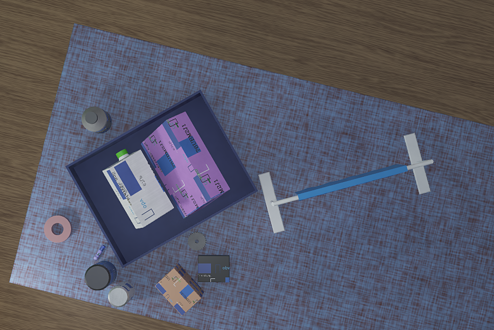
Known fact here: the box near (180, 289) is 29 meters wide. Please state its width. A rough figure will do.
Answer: Roughly 0.1 meters. The 29 meters figure must have the wrong number or unit.
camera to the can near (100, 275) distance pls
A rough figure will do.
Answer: 2.4 meters.
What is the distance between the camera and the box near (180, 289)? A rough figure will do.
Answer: 2.4 meters.
